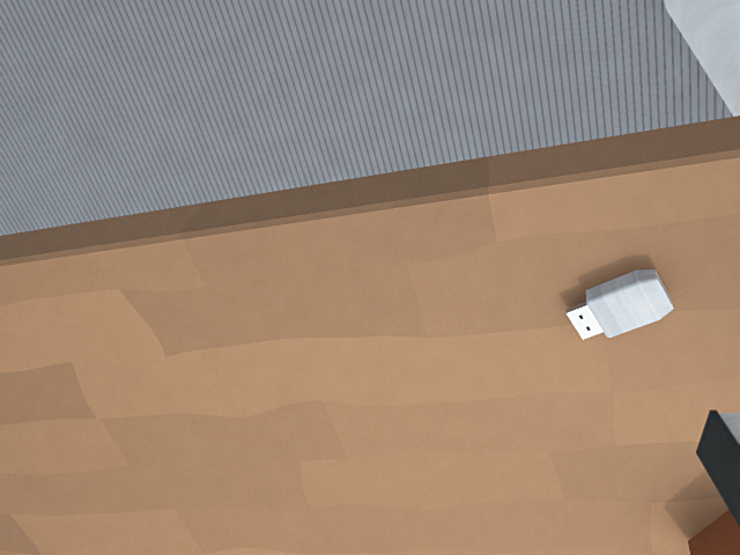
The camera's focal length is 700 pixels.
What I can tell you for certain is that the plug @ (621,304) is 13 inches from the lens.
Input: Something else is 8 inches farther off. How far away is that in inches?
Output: It works out to 21 inches.
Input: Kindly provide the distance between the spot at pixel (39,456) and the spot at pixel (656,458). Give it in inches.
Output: It comes to 16 inches.
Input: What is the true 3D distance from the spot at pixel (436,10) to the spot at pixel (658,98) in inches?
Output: I get 19 inches.
